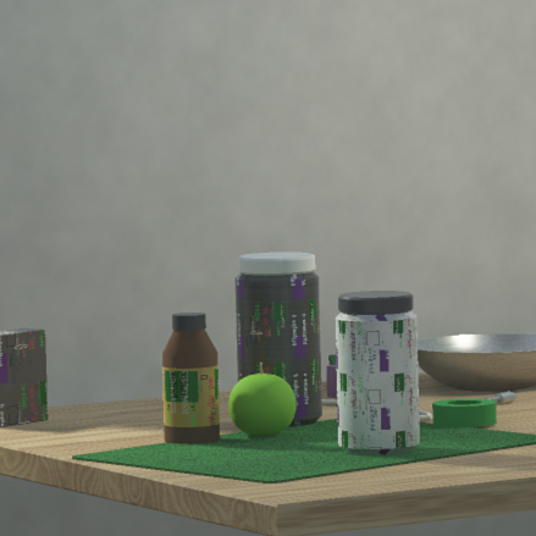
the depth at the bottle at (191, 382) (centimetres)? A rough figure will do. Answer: Somewhere near 429 cm.
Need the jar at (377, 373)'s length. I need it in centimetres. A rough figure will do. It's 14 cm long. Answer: No need to estimate: it's 14 cm.
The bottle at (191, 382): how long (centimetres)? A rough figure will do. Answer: 11 cm end to end.
